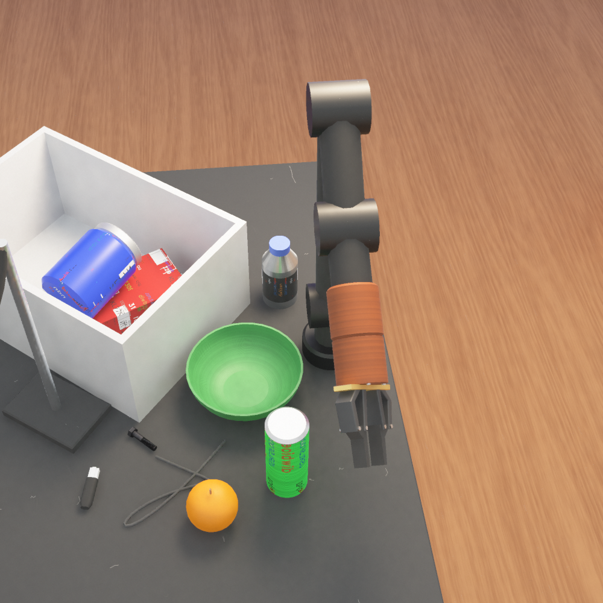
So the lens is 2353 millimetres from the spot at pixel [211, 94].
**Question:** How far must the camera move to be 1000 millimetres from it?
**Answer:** 1353 millimetres.

